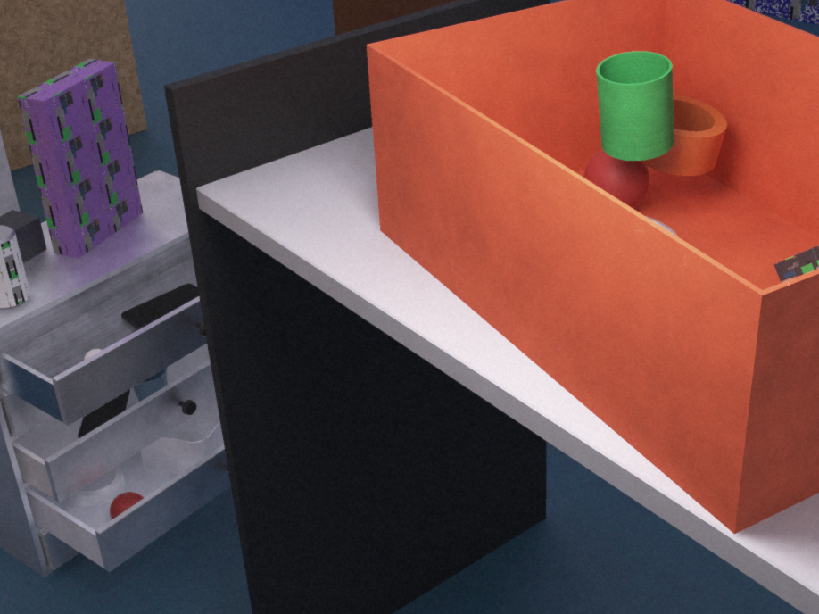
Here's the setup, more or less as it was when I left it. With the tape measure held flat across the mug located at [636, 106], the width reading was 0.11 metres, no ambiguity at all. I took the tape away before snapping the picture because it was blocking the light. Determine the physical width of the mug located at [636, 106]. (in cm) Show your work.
Actual span ≈ 11.0 cm, as given
Answer: 11.0 cm
